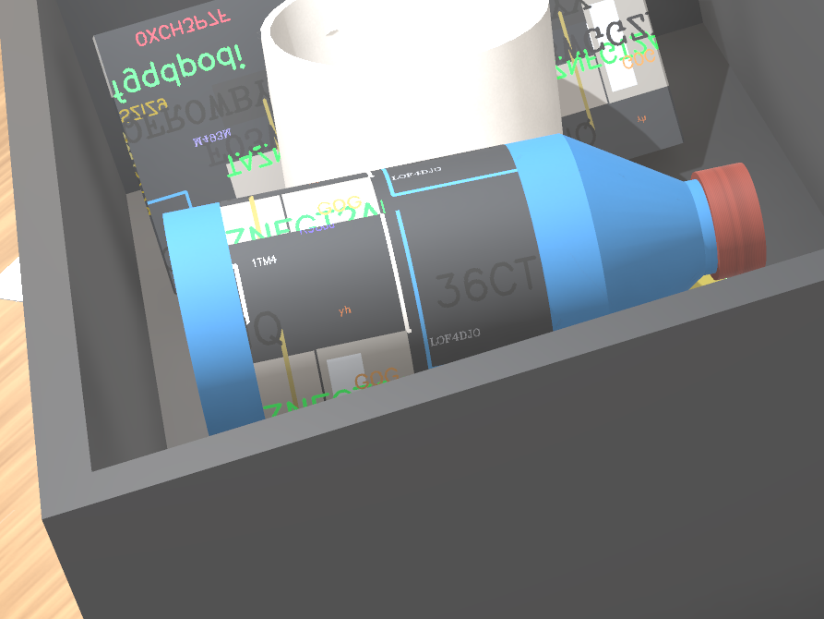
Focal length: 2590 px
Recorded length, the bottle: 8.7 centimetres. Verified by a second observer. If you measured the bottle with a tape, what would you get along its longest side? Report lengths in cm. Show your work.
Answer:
Real size = 8.7 cm (as stated)
There's nothing to calculate: the length is 8.7 cm.
